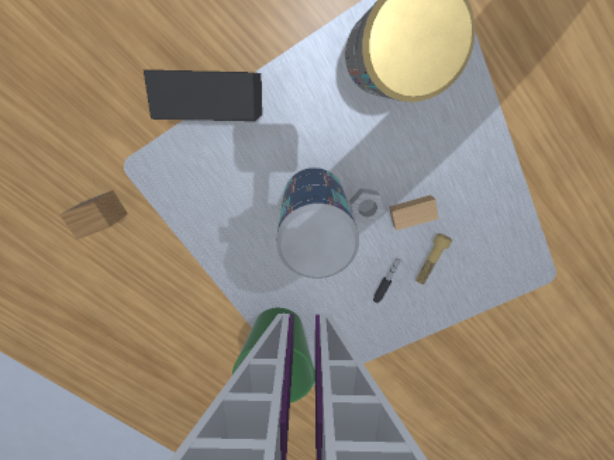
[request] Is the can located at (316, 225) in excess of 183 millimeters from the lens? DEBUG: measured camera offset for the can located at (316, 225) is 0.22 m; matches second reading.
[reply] yes
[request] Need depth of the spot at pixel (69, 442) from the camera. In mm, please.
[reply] about 1224 millimeters
